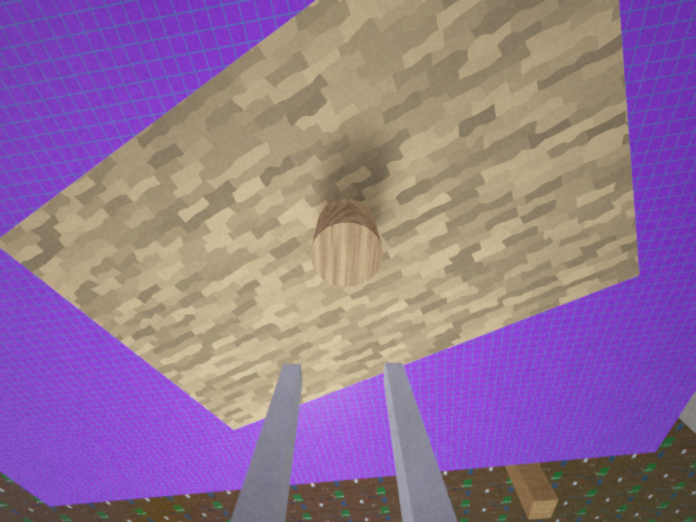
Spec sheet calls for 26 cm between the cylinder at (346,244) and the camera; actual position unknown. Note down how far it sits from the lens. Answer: That's 23.2 cm.
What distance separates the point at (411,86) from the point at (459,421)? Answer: Looks like 47.3 cm.
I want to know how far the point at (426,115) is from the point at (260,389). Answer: It's about 40.3 cm.
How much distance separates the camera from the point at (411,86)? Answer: Estimated at 23.6 cm.
